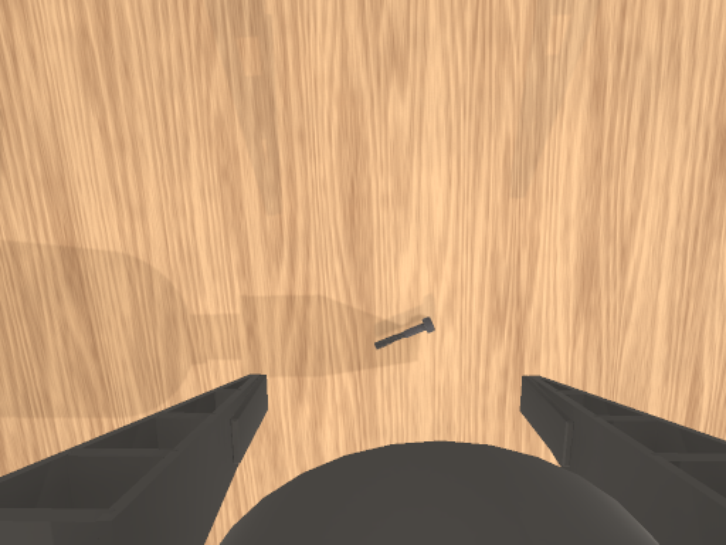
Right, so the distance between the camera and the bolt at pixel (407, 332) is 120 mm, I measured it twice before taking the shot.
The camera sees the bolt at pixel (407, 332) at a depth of 120 mm.
